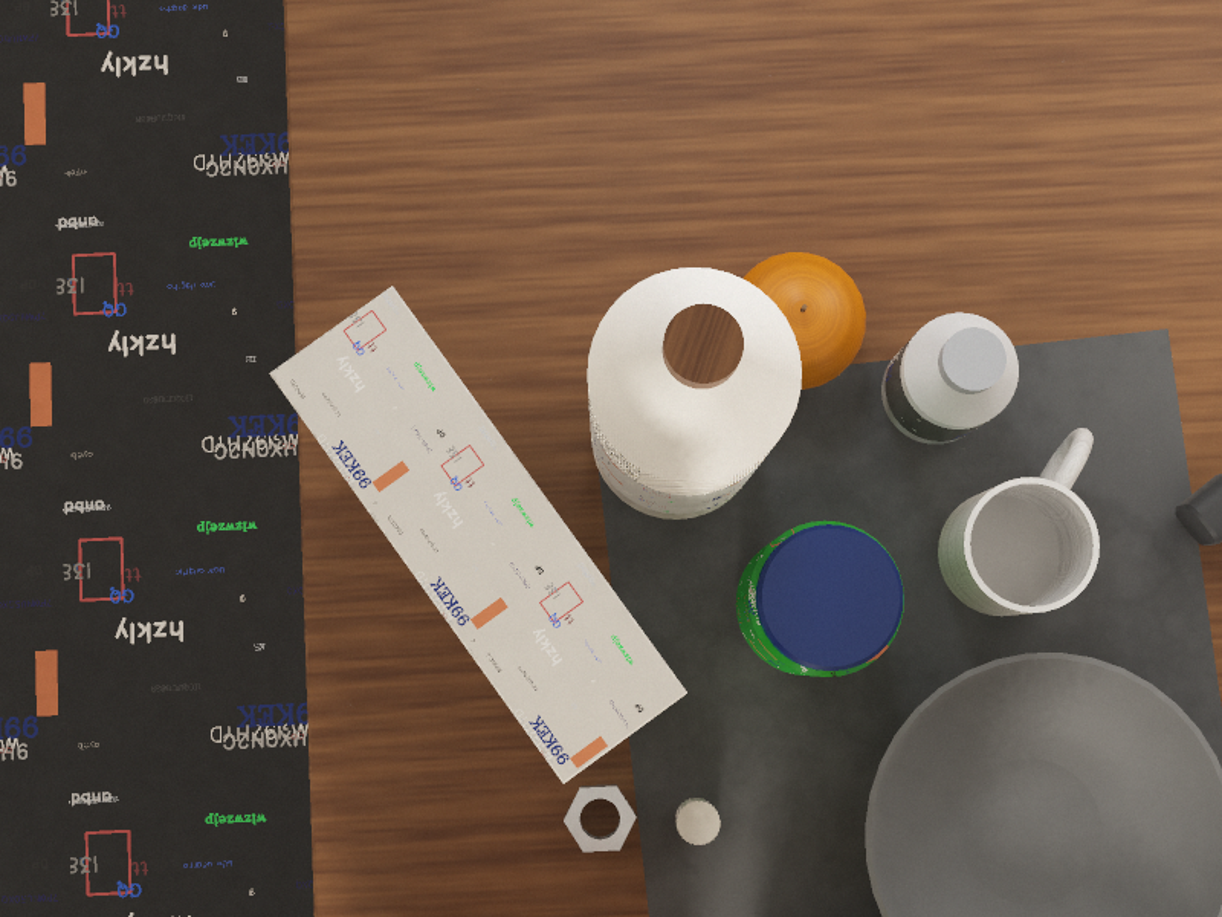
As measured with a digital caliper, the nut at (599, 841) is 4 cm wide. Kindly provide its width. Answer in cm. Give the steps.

Real span: about 4.0 cm (from the question)
No estimate is needed, so the answer is 4.0 cm.
